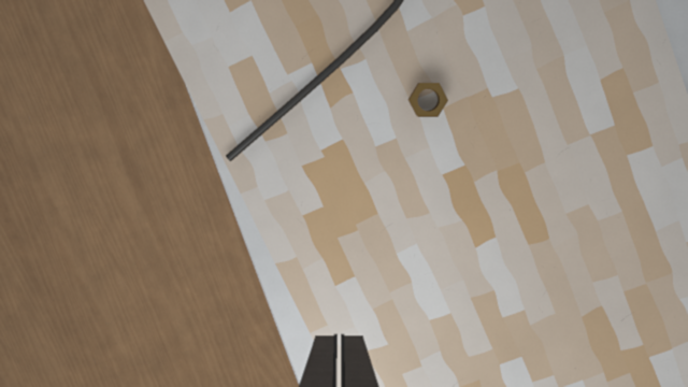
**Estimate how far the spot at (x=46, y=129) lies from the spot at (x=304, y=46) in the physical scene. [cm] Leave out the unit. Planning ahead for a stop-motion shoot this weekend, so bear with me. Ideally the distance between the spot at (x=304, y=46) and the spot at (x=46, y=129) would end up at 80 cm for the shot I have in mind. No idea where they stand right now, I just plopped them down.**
111.1

